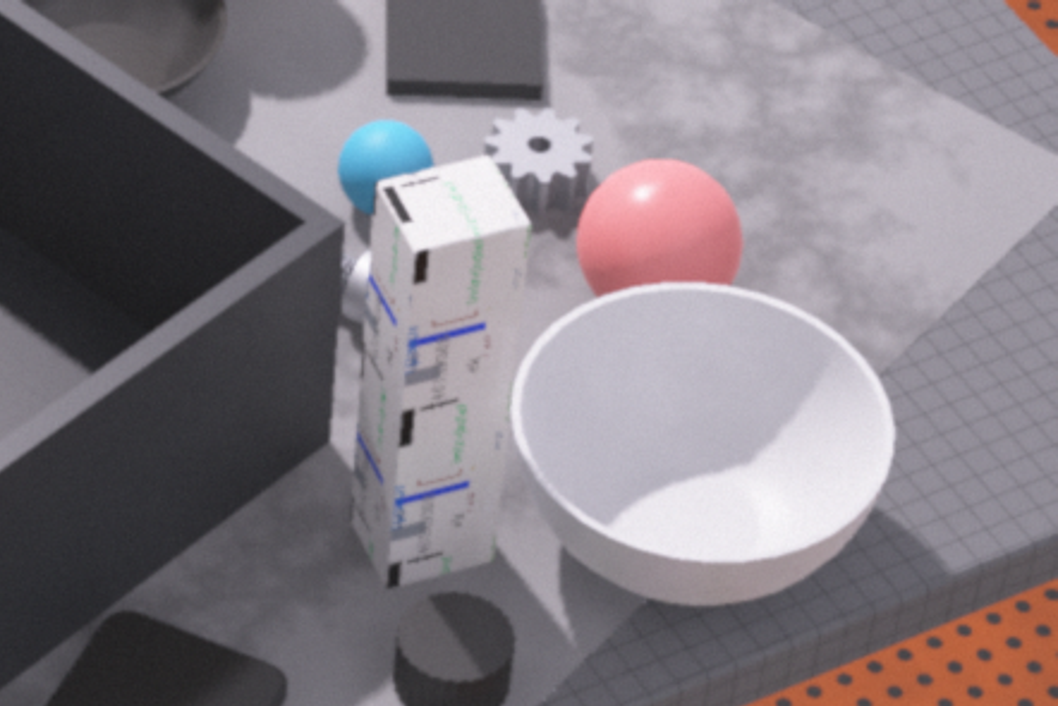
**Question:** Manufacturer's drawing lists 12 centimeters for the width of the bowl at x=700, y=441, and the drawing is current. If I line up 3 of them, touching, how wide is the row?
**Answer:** 36 centimeters

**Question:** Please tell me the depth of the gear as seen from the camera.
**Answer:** Roughly 150 centimeters

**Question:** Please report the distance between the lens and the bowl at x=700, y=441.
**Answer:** Roughly 143 centimeters

